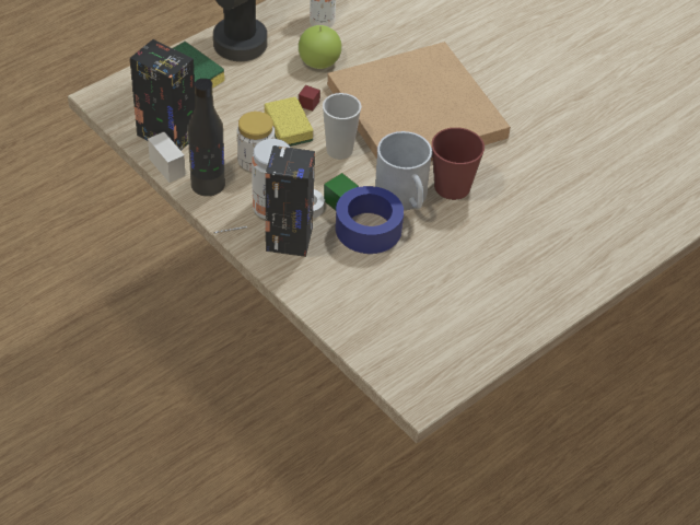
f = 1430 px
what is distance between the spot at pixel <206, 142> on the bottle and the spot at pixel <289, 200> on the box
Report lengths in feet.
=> around 0.6 feet
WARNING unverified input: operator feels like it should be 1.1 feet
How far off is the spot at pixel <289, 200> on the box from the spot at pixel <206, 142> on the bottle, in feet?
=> around 0.6 feet
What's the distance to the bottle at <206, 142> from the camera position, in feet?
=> around 7.8 feet
